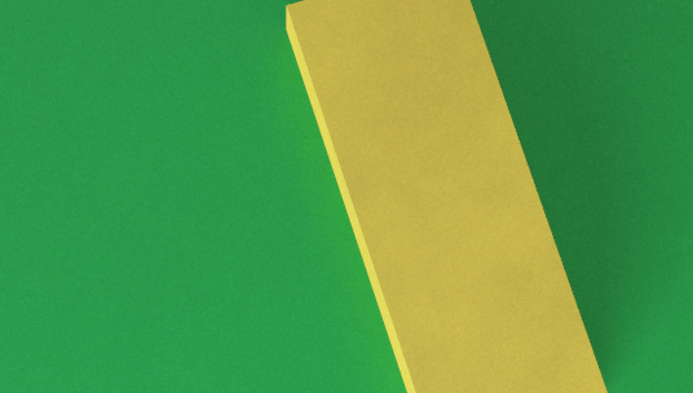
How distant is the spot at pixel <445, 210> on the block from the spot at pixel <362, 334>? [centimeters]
5.1
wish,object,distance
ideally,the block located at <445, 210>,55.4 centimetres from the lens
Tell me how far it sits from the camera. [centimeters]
55.1
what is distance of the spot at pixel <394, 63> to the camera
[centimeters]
55.7
